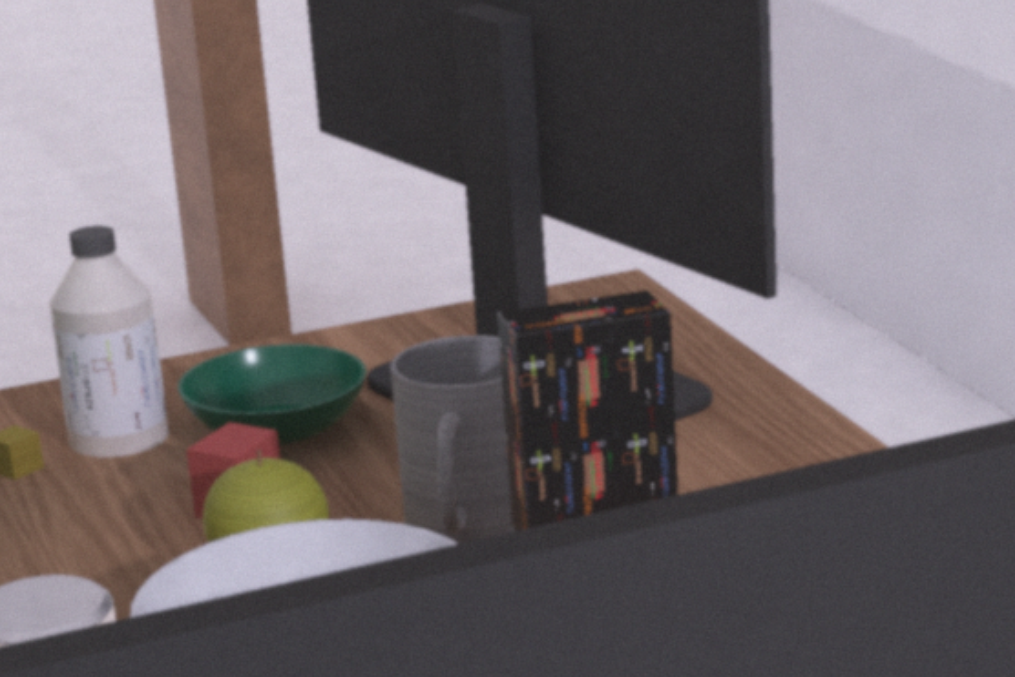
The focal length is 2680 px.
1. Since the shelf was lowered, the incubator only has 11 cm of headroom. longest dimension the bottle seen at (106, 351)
16 cm
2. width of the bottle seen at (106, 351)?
7 cm
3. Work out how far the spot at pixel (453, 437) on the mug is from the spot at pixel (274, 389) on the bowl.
33 cm
